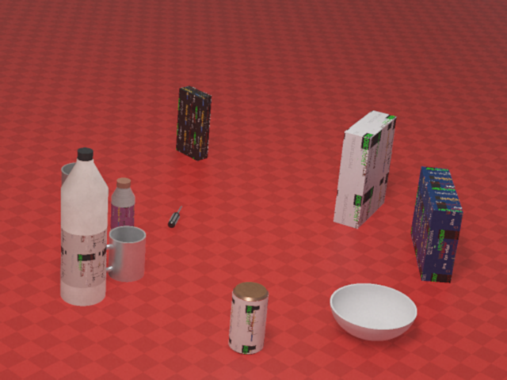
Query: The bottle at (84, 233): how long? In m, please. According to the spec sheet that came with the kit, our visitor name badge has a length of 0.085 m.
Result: Probably 0.32 m.
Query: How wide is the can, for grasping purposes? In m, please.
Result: About 0.07 m.
